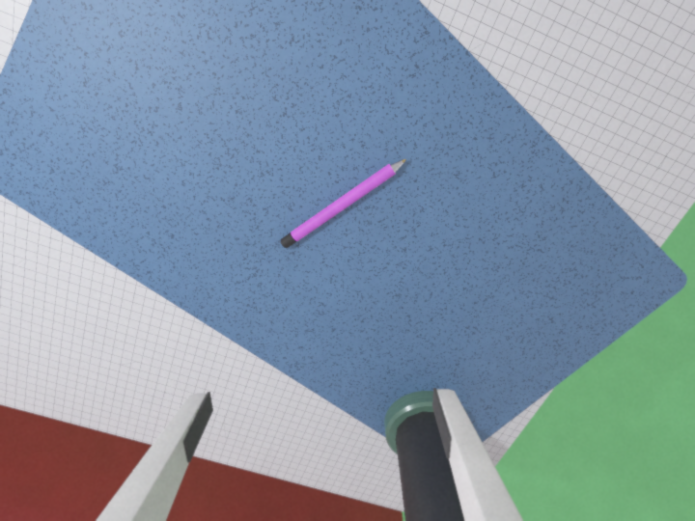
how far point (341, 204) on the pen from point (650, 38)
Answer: 269 mm
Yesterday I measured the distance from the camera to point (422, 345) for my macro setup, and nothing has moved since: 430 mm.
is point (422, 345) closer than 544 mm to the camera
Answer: Yes
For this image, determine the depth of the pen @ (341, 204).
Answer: 357 mm
